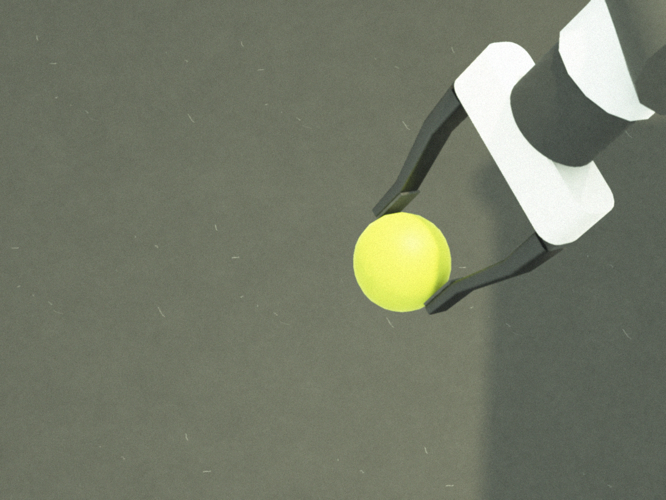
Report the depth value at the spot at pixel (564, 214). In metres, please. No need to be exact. 0.93
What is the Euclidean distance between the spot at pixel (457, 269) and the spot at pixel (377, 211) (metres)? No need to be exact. 1.17
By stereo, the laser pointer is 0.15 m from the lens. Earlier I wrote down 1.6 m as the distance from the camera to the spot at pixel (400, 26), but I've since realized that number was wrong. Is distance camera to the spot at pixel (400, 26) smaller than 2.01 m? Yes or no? no
